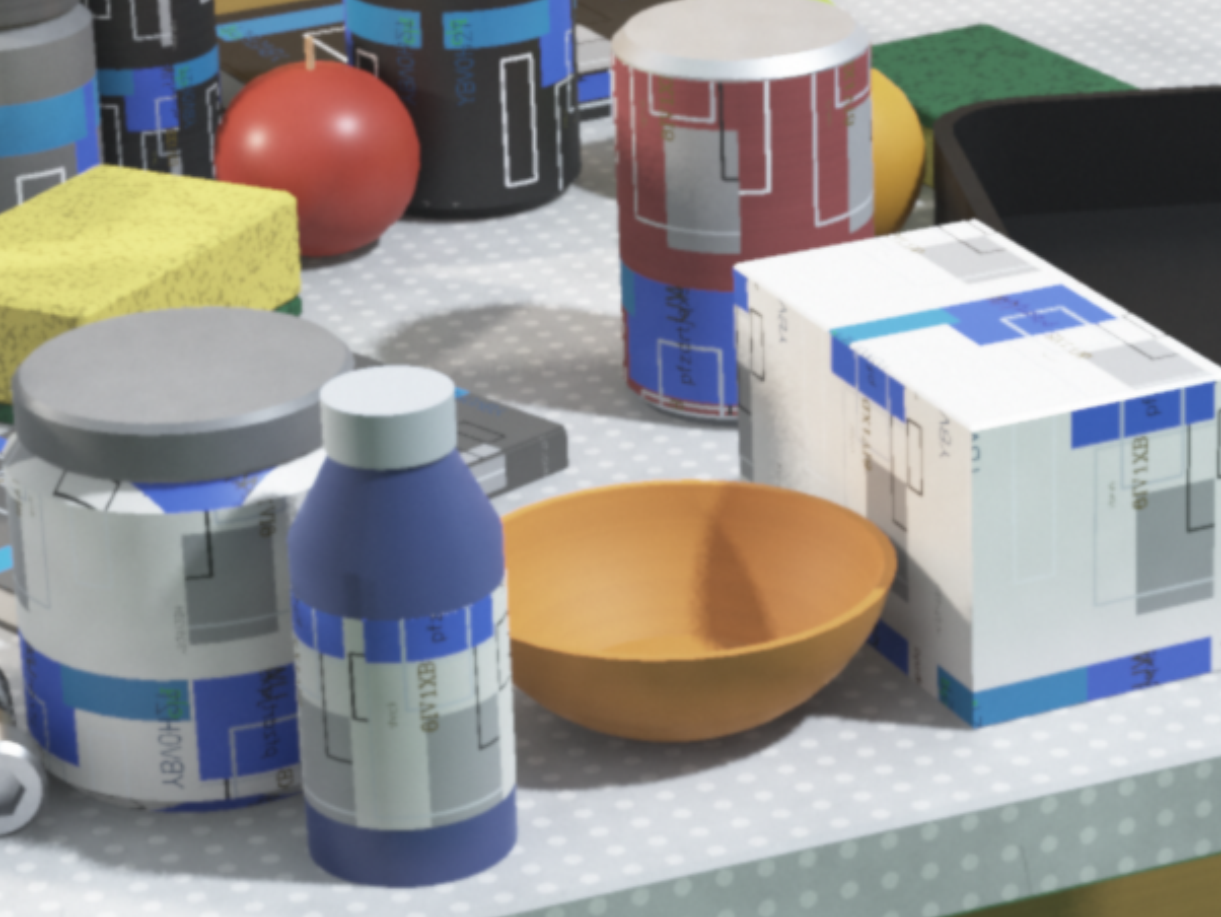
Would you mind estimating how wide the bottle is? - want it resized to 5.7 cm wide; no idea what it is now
I'd put it at 4.8 cm.

